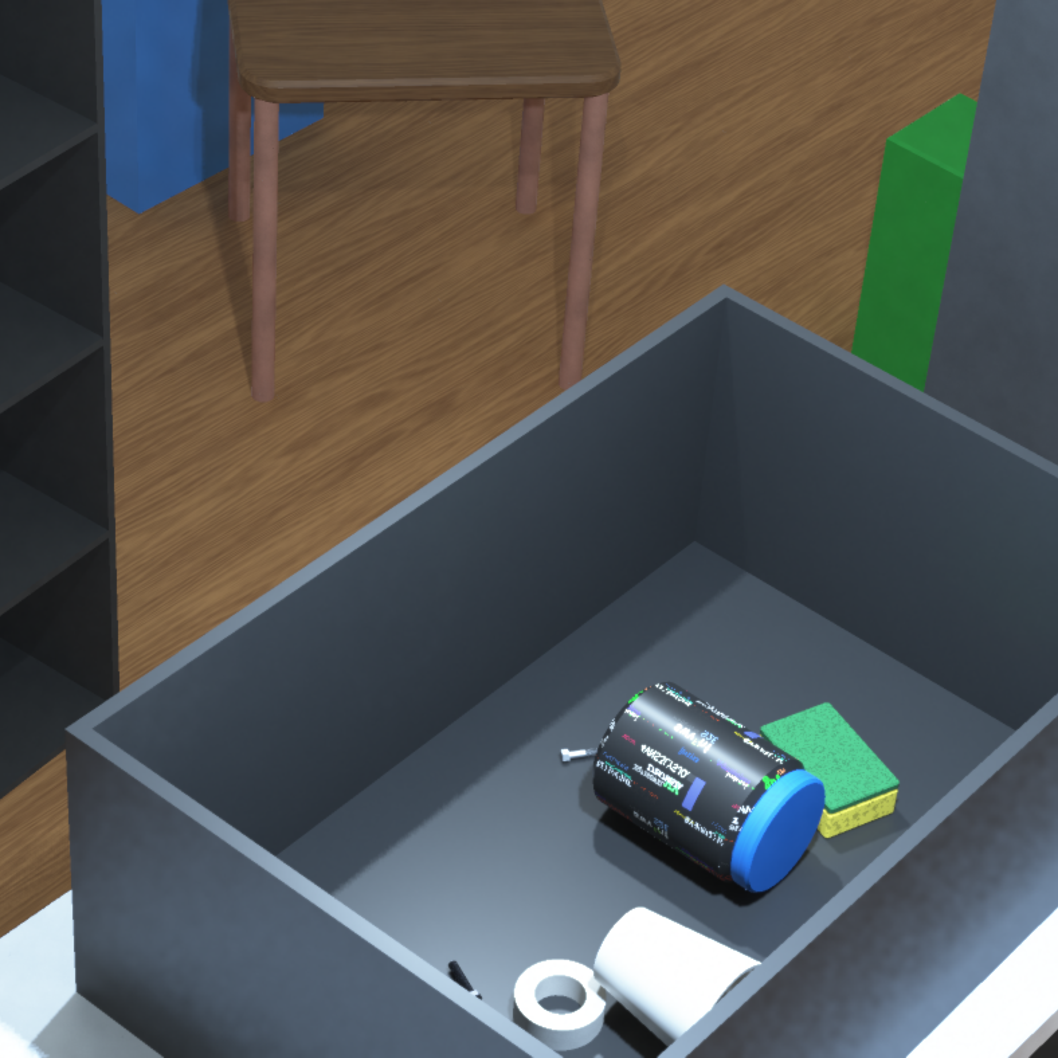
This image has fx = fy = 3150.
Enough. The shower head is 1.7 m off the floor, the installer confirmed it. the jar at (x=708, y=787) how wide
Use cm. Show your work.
Depth ≈ 198.1 cm
Opposite edges: (670, 846), (744, 728)
Span in pixels = √((744 - 670)² + (846 - 728)²) = 139 px
Actual span = depth × span in pixels / focal length = 198.1 × 139 / 3150 = 8.7 cm
